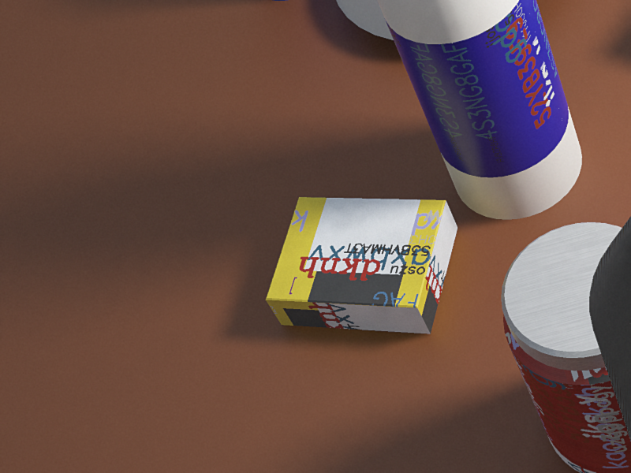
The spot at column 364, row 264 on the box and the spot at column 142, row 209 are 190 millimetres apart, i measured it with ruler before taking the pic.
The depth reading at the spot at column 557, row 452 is 765 millimetres.
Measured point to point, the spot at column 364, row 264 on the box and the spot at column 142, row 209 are 190 millimetres apart.
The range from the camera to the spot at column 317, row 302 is 845 millimetres.
